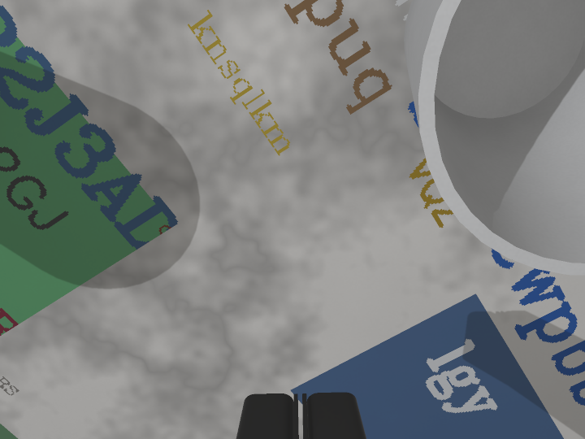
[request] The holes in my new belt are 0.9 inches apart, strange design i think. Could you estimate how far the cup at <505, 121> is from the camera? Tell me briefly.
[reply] Estimated at 7.1 inches.
